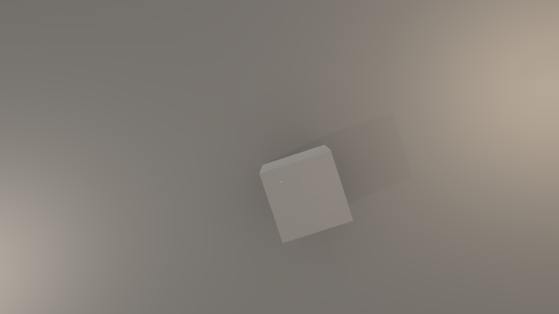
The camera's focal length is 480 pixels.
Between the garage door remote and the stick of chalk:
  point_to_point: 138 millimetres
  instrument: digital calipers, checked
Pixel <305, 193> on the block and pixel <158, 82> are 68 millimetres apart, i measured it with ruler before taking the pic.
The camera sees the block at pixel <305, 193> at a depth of 155 millimetres.
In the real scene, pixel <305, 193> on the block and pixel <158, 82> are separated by 68 millimetres, point to point.
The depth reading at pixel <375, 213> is 179 millimetres.
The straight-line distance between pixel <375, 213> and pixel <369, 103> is 41 millimetres.
